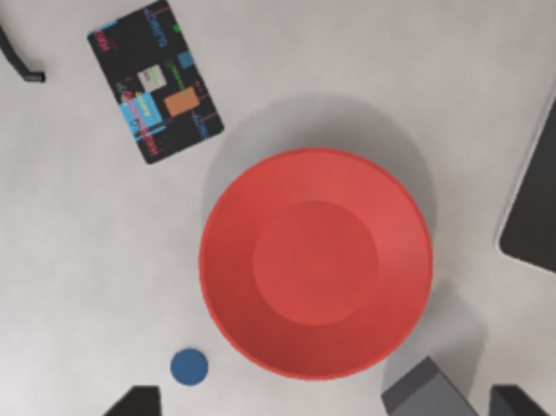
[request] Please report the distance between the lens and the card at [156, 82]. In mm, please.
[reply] 436 millimeters
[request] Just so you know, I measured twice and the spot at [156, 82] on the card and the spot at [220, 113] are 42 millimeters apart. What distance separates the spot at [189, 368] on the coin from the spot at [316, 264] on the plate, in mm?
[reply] 106 millimeters
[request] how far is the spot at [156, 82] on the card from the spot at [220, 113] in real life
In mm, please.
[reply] 42 millimeters
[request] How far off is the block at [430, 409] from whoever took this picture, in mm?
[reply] 390 millimeters
